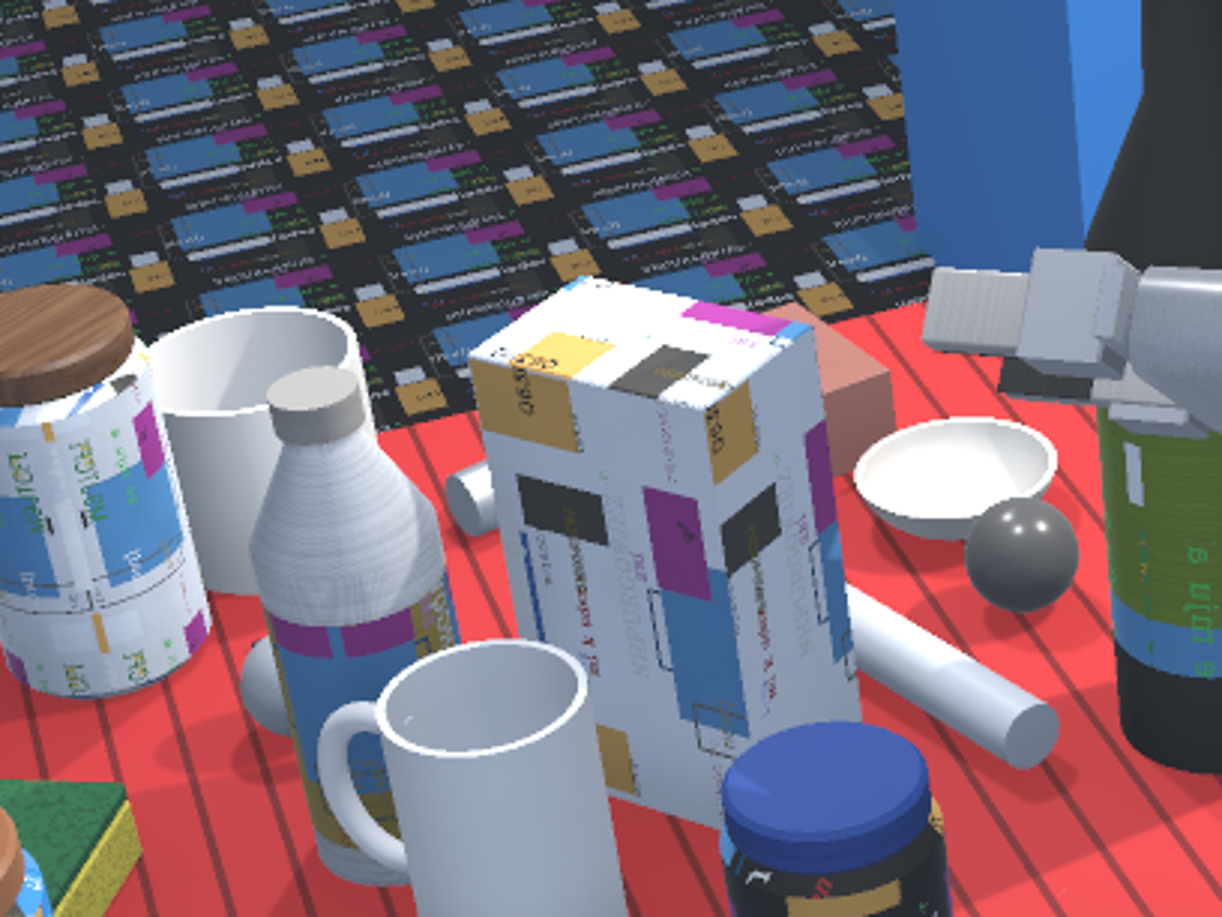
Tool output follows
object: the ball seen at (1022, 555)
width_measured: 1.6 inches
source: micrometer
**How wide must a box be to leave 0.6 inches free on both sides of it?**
2.8 inches

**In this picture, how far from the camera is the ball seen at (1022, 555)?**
50.3 inches

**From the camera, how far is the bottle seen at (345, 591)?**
44.9 inches

